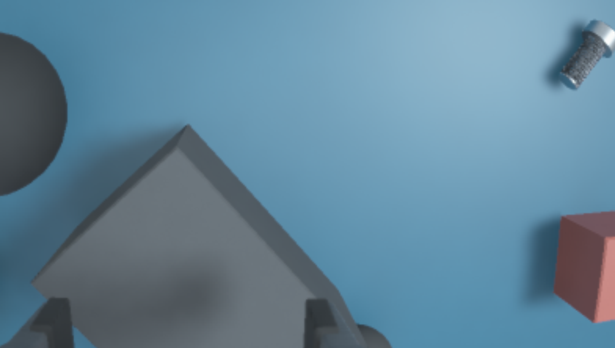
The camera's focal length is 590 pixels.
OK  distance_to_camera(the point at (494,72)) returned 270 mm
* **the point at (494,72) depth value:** 270 mm.
